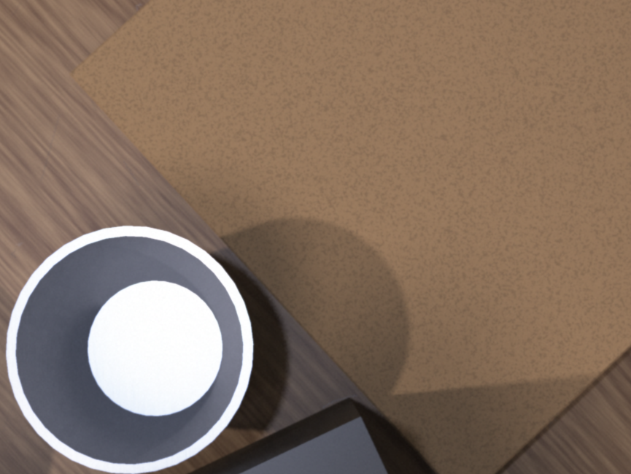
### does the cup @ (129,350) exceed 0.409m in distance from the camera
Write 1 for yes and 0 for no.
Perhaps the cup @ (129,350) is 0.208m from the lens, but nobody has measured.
1

